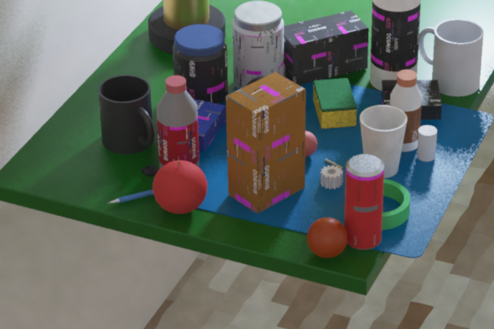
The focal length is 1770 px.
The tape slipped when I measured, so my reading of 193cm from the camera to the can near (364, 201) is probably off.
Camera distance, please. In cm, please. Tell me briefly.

The depth at the can near (364, 201) is 245cm.

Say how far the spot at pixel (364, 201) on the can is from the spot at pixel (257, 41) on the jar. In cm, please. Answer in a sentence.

Taking depth into account, the spot at pixel (364, 201) on the can and the spot at pixel (257, 41) on the jar are 43cm apart.

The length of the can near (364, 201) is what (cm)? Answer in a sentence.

The overall length of the can near (364, 201) works out to 14cm.

